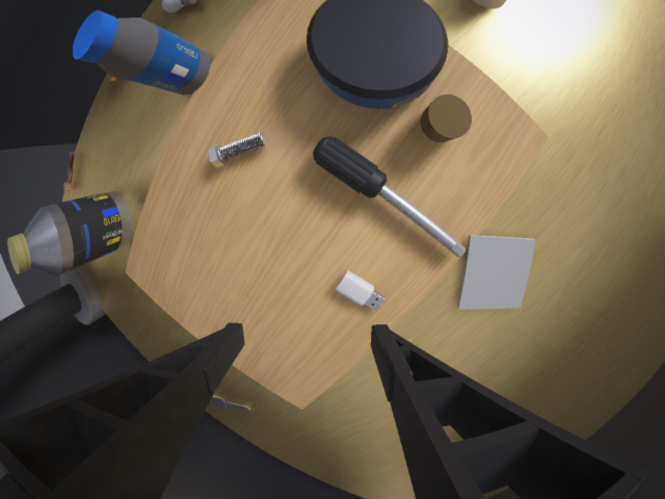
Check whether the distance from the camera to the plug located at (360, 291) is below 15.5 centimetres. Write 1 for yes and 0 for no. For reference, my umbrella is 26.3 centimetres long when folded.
0
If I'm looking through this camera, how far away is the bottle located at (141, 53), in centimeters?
10
